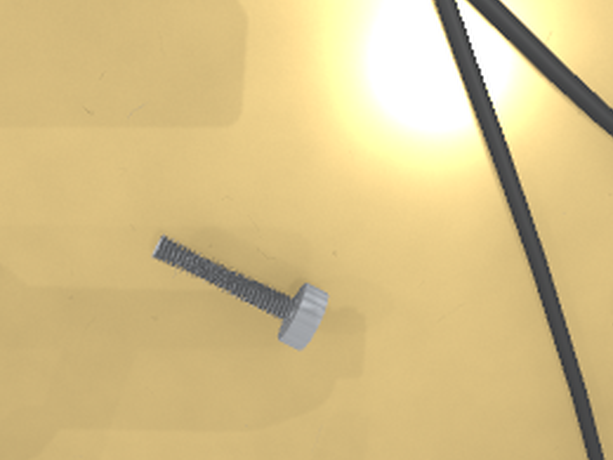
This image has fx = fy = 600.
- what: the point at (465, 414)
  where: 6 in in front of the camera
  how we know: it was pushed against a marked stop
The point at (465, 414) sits 6 in from the camera.
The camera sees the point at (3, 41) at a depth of 5 in.
